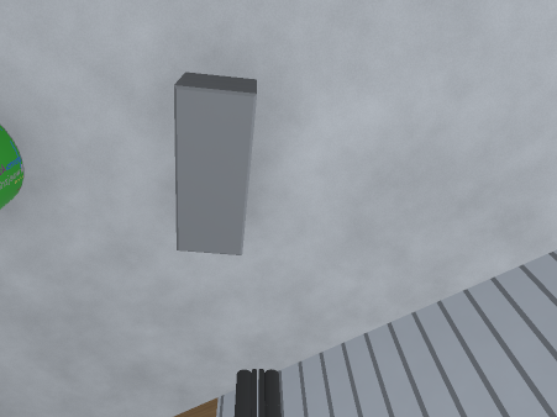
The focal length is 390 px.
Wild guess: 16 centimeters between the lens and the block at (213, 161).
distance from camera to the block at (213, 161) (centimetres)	21
